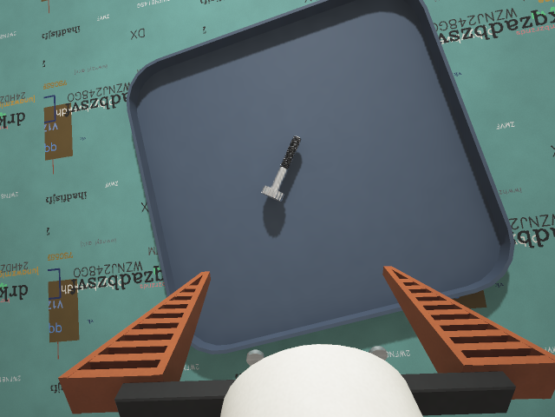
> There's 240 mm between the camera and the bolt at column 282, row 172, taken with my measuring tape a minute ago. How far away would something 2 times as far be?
That would be 480 mm.
